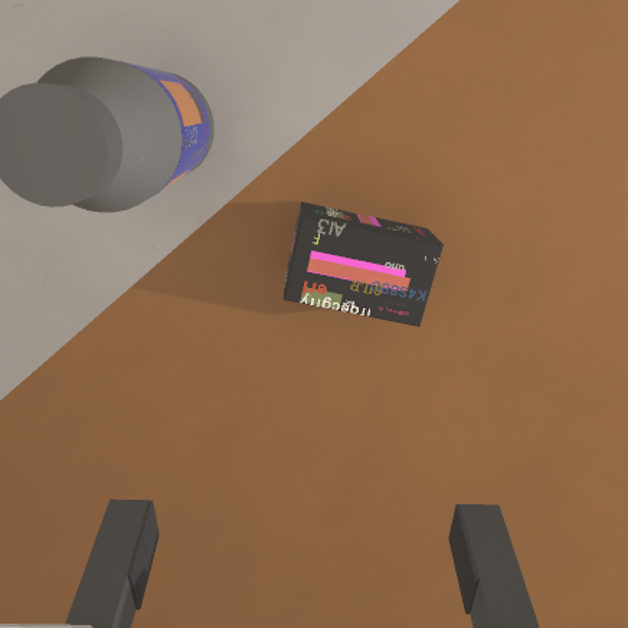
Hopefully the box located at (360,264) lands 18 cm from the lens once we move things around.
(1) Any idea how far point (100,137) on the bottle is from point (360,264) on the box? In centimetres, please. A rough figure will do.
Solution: 13 cm
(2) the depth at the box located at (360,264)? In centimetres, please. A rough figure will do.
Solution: 25 cm
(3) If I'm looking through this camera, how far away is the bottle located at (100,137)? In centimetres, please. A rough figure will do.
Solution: 14 cm
